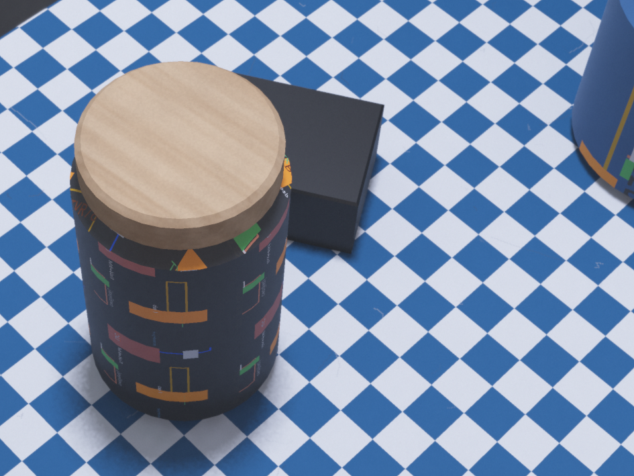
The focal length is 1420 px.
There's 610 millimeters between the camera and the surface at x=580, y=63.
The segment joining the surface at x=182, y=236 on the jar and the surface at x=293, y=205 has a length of 127 millimeters.
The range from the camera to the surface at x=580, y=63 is 610 millimeters.
